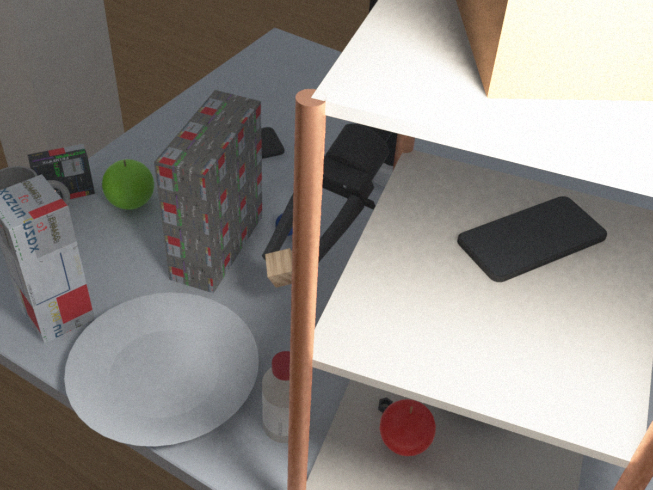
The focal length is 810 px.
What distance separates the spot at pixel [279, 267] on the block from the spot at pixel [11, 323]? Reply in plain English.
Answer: About 371 millimetres apart.
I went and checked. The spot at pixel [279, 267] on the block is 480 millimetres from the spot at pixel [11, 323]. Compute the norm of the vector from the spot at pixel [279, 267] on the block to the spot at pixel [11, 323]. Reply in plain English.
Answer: 480 millimetres
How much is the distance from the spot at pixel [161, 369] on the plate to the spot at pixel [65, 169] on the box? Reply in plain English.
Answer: I get 474 millimetres.
